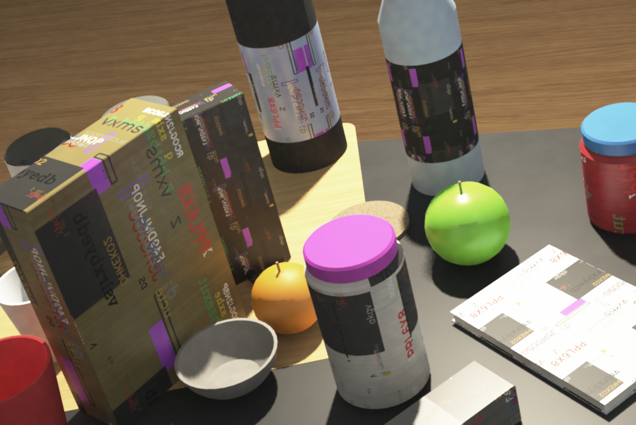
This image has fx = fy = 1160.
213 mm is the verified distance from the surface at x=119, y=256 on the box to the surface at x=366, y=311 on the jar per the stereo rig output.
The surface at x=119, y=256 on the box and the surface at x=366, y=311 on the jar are 213 mm apart.
